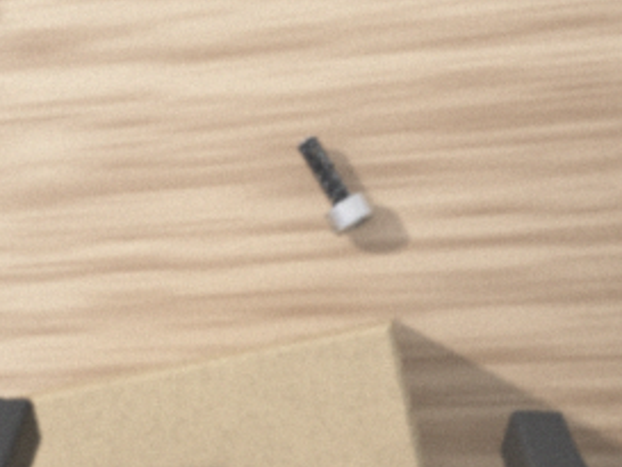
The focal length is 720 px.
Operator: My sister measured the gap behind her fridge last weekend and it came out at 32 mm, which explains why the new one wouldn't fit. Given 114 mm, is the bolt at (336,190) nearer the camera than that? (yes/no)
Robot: no
